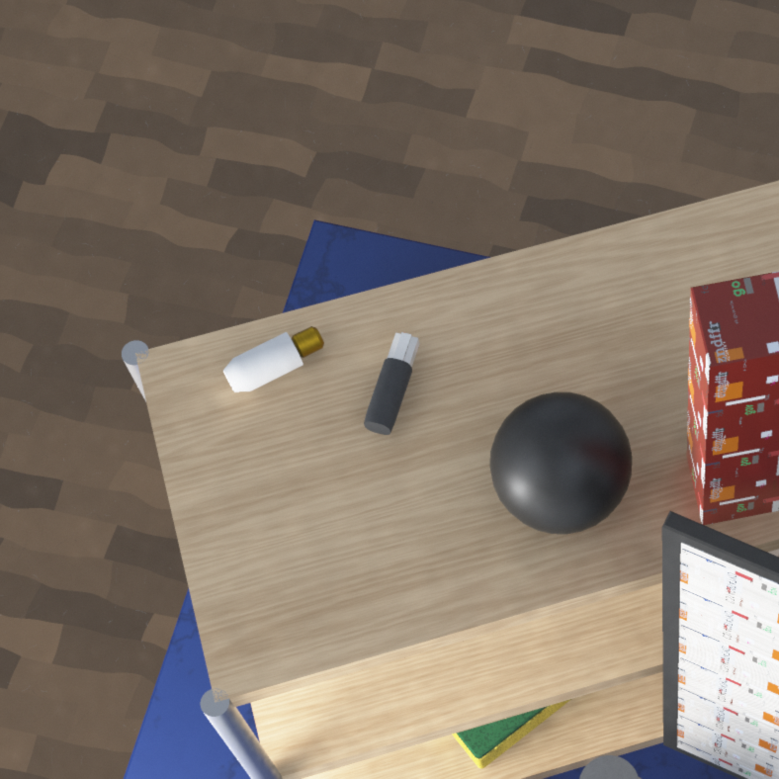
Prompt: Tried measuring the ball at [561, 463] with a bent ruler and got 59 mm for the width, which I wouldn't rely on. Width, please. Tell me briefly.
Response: Close to 65 mm.

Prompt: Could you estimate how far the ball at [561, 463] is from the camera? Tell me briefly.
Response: Somewhere near 990 mm.

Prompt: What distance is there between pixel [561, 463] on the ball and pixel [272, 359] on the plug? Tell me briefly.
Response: The distance is about 168 mm.

